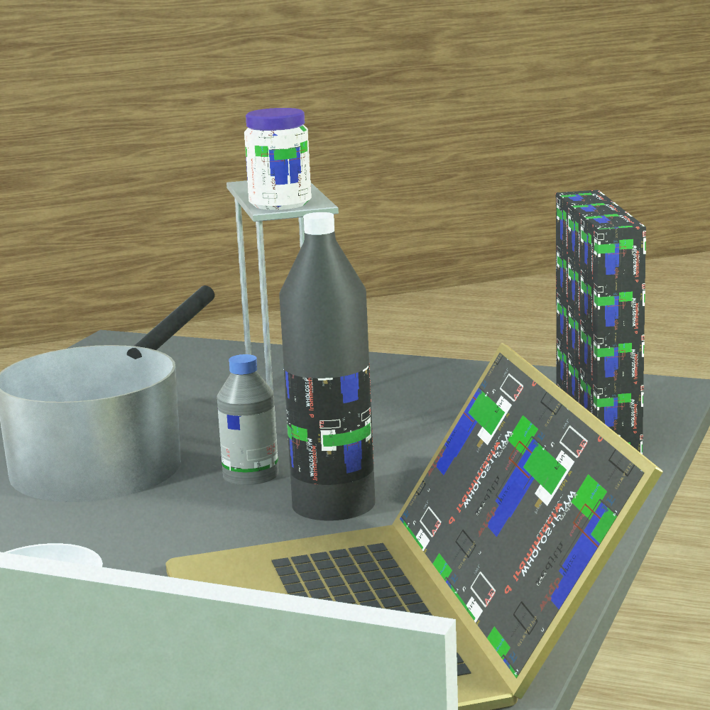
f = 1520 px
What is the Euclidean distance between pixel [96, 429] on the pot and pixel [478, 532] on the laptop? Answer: 0.5 metres
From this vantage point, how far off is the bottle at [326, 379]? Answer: 1.5 metres
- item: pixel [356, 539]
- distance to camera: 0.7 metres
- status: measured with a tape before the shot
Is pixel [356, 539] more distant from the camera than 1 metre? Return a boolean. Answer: False
